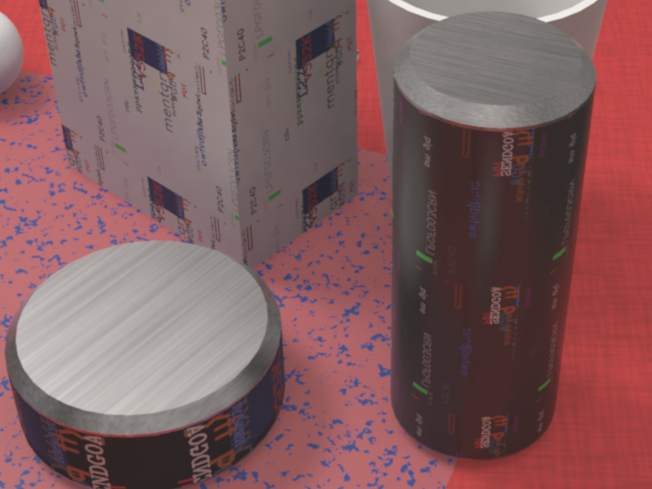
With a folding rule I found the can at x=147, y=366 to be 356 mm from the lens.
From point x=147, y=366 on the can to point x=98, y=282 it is 37 mm.
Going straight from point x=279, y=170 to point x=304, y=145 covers 12 mm.
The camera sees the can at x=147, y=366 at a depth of 356 mm.
